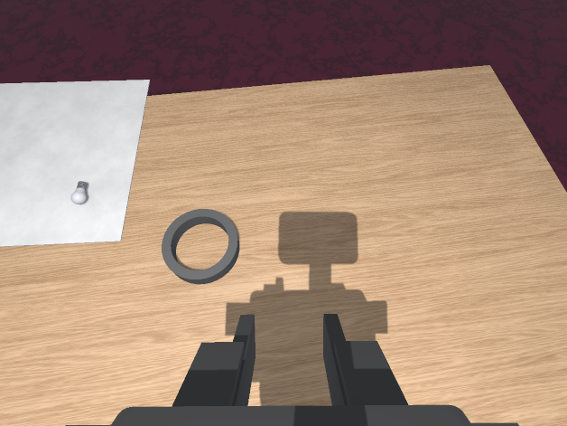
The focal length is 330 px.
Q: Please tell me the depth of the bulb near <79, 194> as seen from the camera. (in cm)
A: Roughly 46.6cm.
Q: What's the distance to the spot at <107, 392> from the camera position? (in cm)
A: Looks like 37.5cm.
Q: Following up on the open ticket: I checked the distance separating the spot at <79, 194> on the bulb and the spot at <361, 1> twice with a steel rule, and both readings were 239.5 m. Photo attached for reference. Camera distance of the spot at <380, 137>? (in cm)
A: About 54.4cm from the camera.
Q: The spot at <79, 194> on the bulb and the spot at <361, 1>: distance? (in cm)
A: 239.5 m can't be right. It looks like about 239.5cm.
